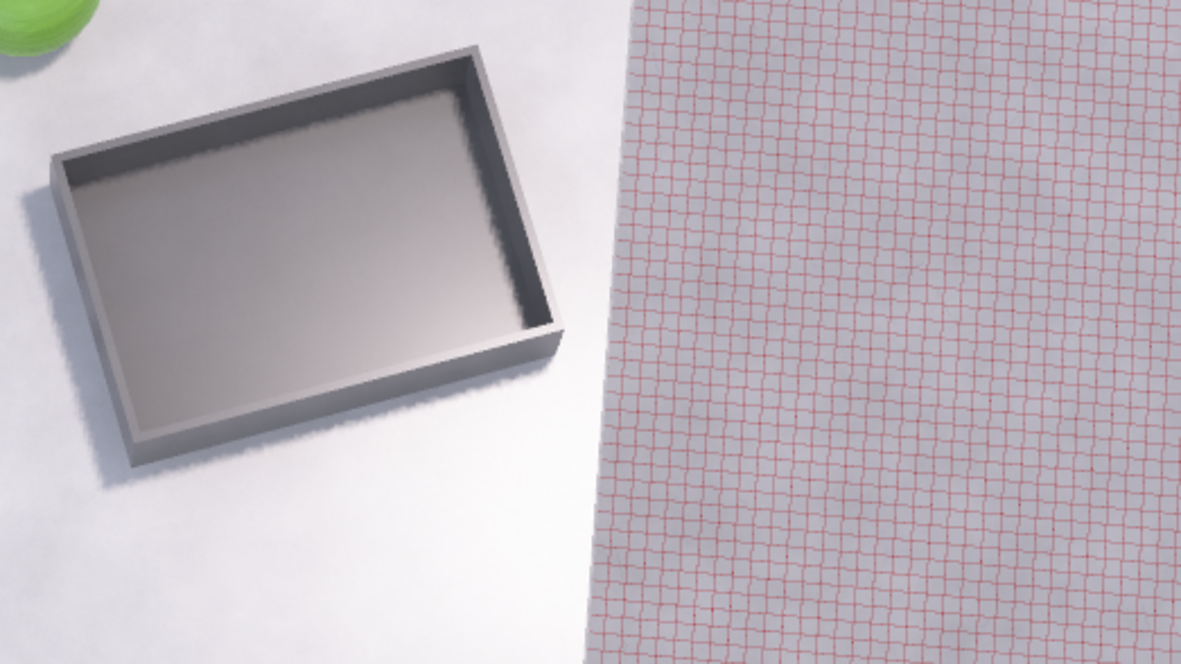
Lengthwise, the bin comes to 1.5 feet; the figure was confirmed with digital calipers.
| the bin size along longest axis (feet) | 1.5 |
